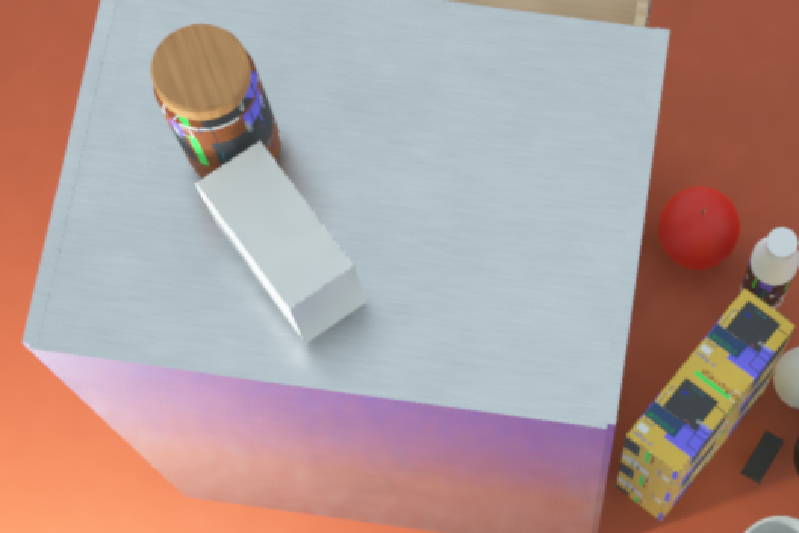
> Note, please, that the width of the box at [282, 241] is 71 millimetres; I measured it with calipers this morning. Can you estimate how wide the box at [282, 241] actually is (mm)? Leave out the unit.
71
